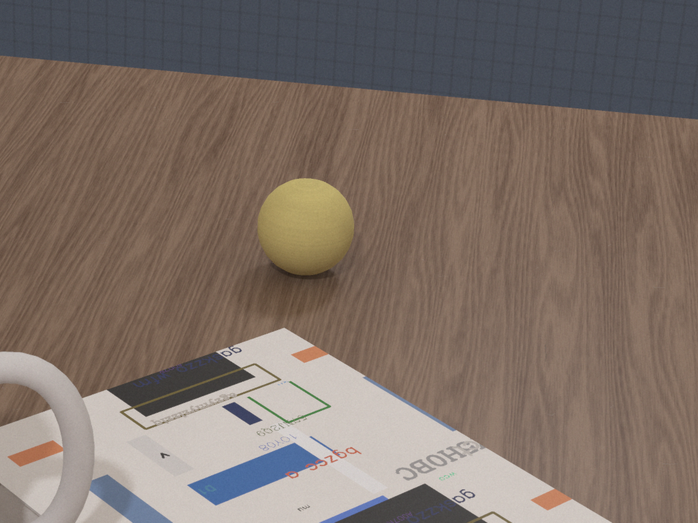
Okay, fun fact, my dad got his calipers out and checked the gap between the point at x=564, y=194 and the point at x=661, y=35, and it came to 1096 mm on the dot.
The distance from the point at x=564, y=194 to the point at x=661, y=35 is 1096 mm.
